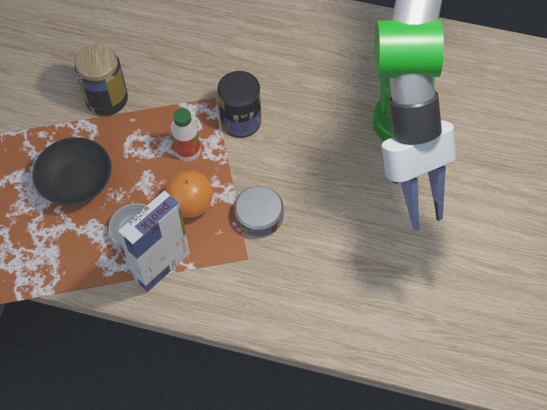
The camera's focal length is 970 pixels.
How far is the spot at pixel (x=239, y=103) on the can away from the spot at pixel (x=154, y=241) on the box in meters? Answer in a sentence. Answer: It comes to 0.31 m.
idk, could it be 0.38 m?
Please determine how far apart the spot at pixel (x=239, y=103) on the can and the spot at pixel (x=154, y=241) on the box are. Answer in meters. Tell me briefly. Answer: Looks like 0.31 m.
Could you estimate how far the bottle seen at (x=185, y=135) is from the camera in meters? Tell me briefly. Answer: 1.67 m, roughly.
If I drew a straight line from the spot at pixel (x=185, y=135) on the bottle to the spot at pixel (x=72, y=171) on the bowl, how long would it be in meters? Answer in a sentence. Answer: I'd say 0.22 m.
